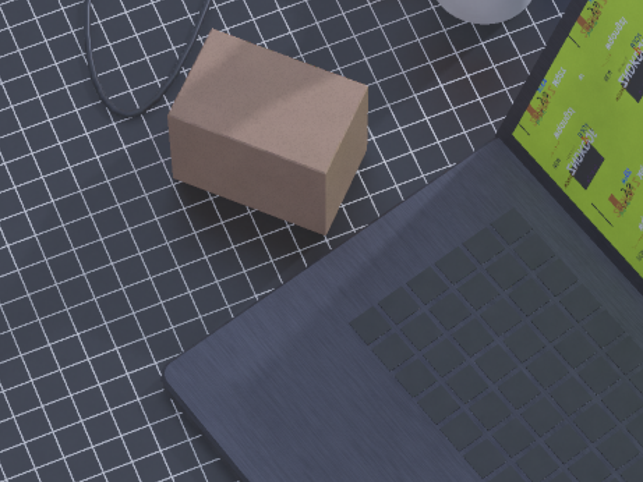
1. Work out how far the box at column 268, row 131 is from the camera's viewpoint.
About 5.5 ft
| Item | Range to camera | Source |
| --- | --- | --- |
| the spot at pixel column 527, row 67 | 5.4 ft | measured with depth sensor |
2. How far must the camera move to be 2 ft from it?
3.4 ft
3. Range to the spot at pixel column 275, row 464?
About 5 ft
